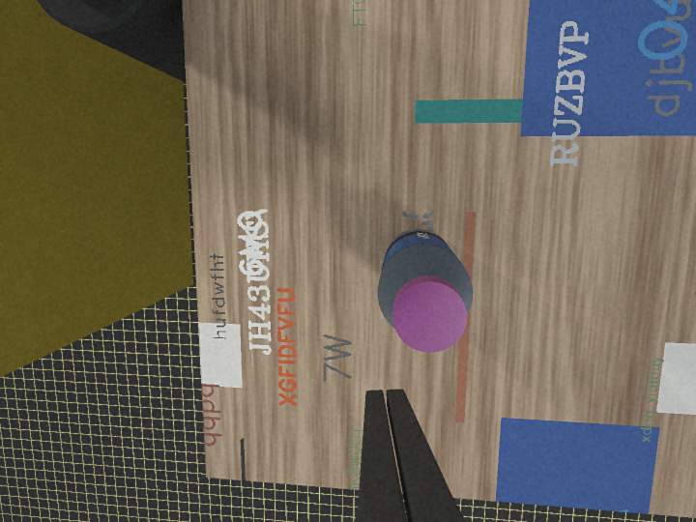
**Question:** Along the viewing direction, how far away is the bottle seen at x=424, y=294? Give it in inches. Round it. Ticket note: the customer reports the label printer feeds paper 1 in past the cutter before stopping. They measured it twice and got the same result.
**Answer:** about 7 in

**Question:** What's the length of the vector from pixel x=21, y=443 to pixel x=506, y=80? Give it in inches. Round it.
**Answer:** about 59 in

